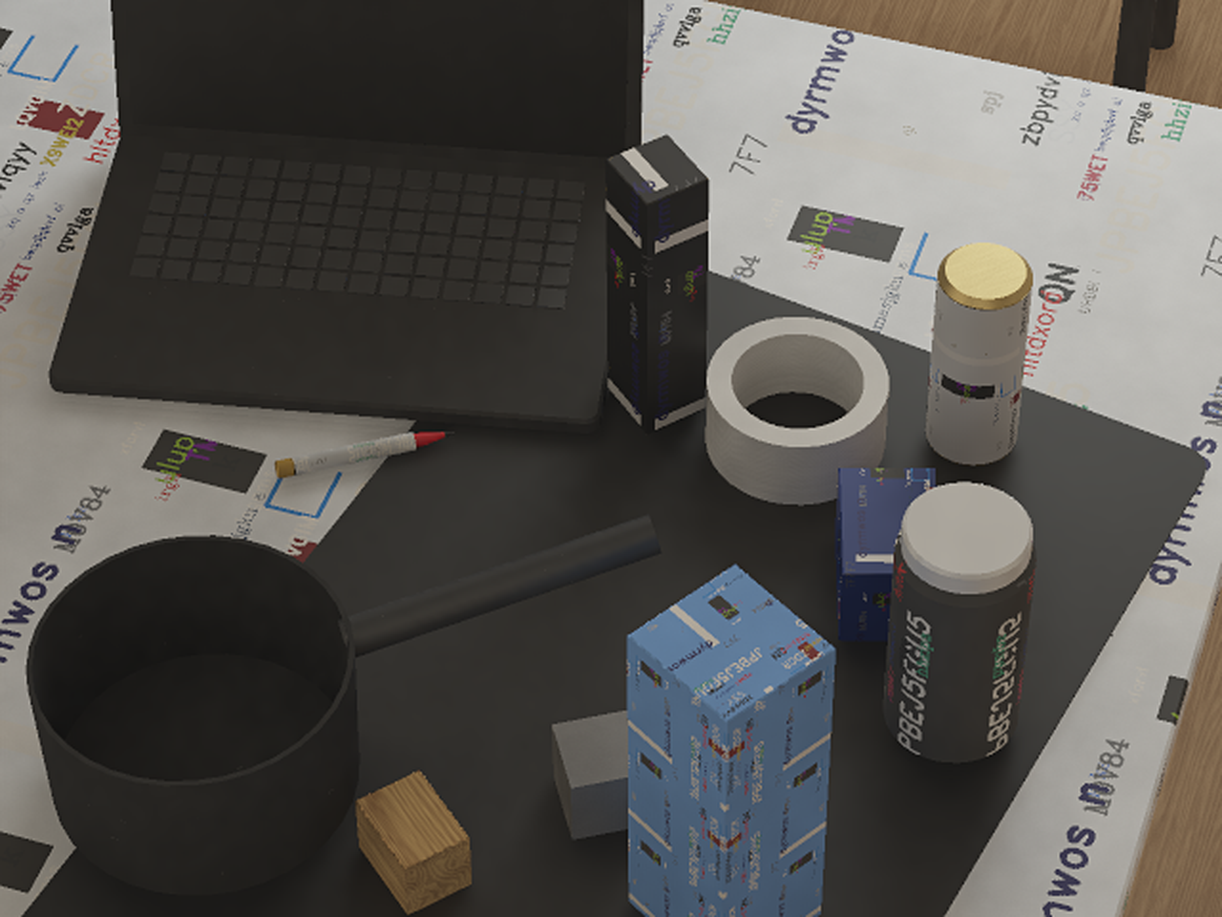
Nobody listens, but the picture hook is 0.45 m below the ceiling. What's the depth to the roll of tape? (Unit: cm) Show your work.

Physical size ~ 10.2 cm
Opposite edges: (707, 410), (886, 410)
Size in pixels = 886 - 707 = 179 px
Focal length ~ 3780 px
Depth = focal length * physical size / size in pixels = 3780 * 10.2 / 179 = 215.4 cm
